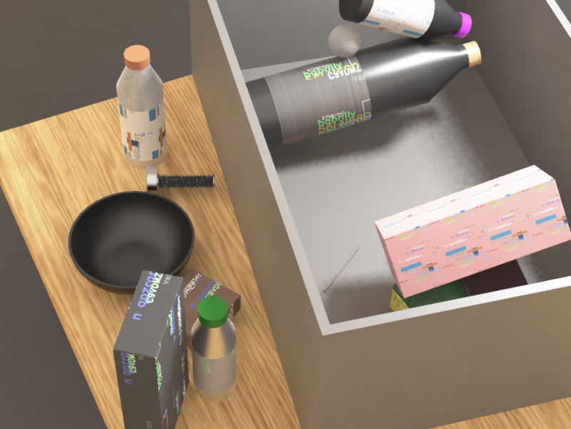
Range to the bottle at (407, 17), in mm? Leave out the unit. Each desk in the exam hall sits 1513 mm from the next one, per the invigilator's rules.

1300

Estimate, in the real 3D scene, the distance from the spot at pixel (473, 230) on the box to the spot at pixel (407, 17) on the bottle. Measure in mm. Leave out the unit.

292

